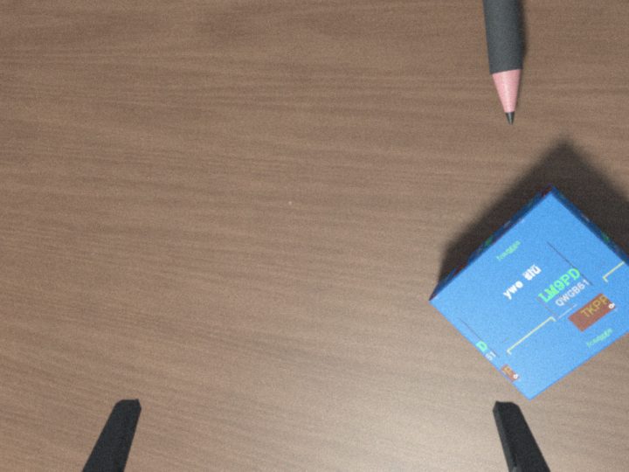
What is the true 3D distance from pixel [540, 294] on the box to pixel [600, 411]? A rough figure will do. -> 3 in
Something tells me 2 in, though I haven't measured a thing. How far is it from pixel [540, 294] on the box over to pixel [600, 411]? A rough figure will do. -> 3 in
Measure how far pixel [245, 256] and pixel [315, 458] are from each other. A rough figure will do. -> 5 in
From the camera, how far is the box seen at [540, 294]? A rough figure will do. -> 9 in
